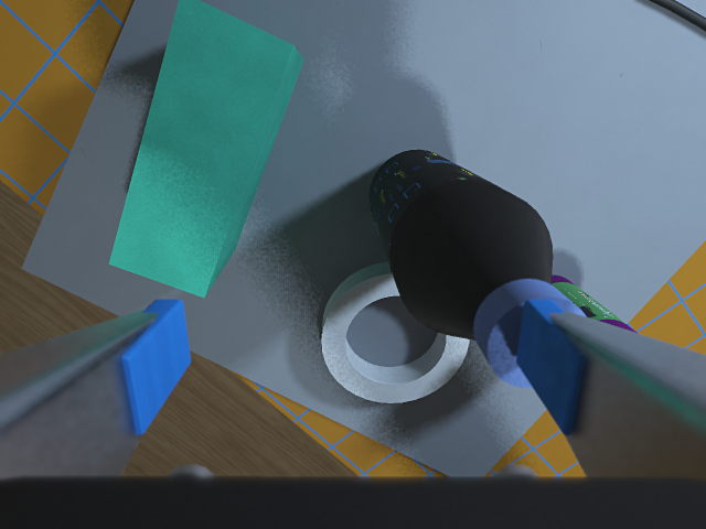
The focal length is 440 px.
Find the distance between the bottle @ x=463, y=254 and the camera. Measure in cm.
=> ~15.3 cm
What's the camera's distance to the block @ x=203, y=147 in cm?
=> ~21.7 cm
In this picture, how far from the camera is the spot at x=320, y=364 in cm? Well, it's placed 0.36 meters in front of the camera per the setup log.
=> 36 cm
